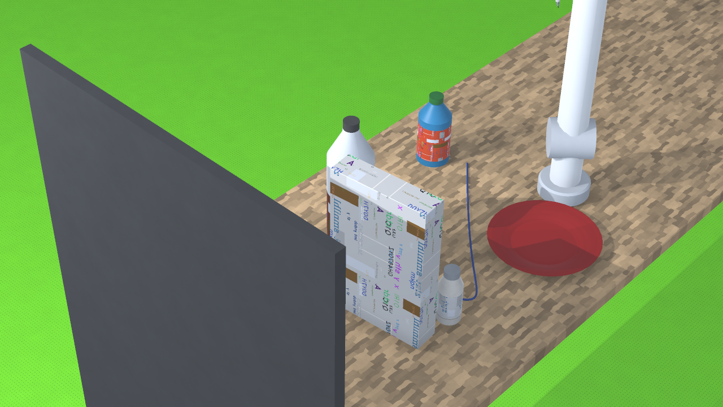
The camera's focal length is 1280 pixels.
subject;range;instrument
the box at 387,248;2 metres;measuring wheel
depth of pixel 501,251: 2.25 metres
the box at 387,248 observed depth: 2 metres
